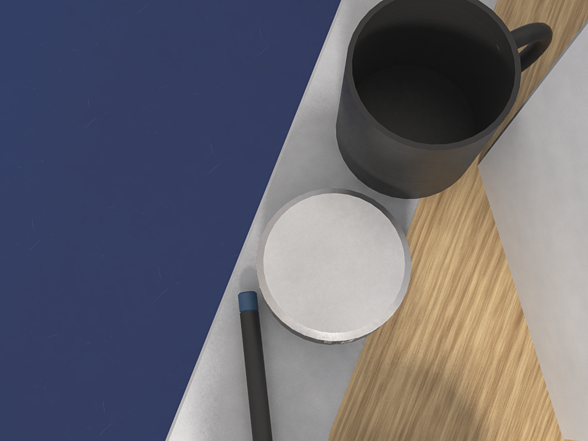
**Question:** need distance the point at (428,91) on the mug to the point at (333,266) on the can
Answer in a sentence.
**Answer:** Going straight from the point at (428,91) on the mug to the point at (333,266) on the can covers 0.132 meters.

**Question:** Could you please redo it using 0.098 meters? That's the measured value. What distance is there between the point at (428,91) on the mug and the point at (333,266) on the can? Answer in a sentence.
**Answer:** Between the point at (428,91) on the mug and the point at (333,266) on the can, the distance is 0.098 meters.

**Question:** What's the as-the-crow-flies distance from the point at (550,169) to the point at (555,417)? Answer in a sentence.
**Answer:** The straight-line distance between the point at (550,169) and the point at (555,417) is 0.117 meters.

